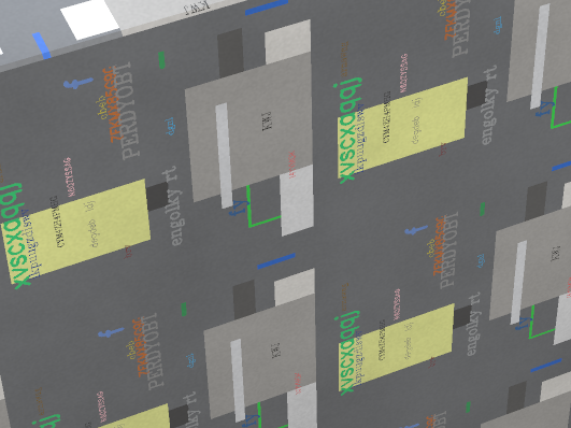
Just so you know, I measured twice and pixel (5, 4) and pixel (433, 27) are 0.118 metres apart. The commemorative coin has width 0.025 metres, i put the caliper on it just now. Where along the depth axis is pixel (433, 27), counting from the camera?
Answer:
0.559 metres.
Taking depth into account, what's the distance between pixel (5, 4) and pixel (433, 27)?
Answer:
I get 0.118 metres.
